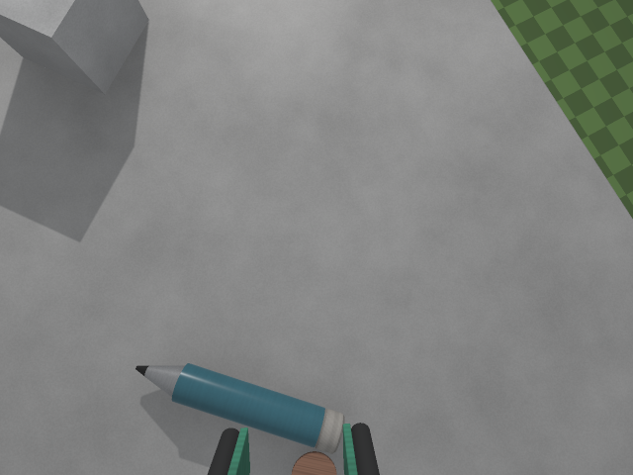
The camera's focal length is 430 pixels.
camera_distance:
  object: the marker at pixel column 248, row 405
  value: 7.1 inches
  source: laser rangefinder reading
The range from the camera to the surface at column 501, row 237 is 8.3 inches.
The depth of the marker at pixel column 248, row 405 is 7.1 inches.
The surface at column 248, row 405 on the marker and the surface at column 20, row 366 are 4.2 inches apart.
